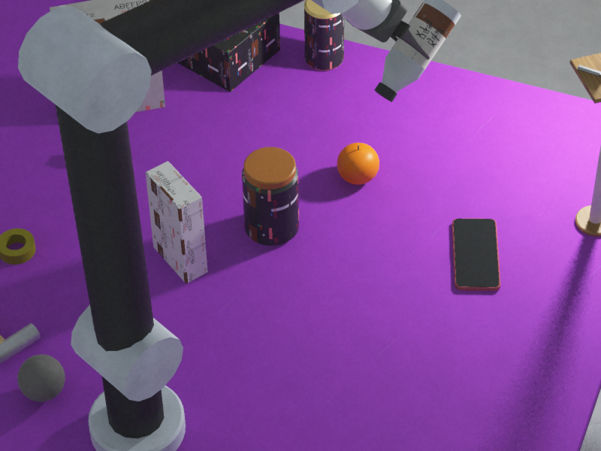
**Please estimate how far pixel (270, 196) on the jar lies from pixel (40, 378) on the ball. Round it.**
0.4 m

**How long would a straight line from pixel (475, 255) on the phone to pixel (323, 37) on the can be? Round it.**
0.5 m

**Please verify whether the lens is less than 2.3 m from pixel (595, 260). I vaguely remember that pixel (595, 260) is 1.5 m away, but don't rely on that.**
nope

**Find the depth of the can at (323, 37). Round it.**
3 m

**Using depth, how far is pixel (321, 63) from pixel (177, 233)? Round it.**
0.5 m

